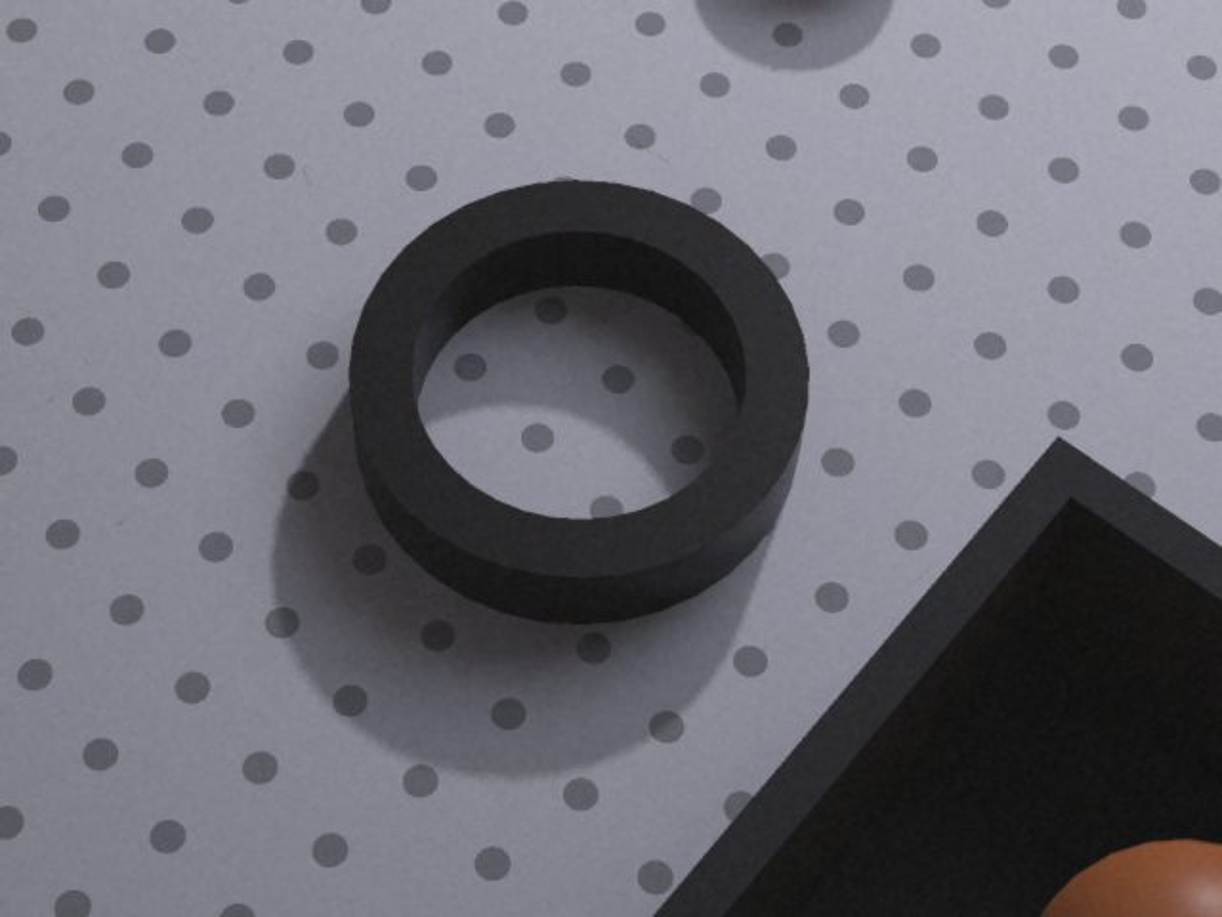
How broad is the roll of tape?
approximately 10.3 centimeters
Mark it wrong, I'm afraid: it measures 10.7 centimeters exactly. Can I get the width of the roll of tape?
10.7 centimeters
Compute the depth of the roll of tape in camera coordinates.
approximately 68.3 centimeters
